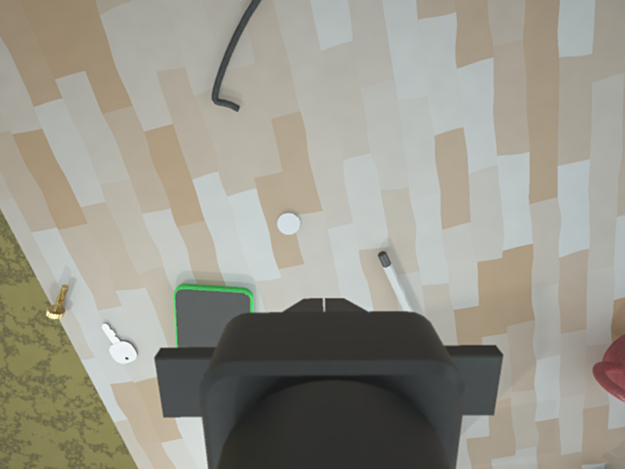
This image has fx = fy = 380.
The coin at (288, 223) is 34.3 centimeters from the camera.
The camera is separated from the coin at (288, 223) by 34.3 centimeters.
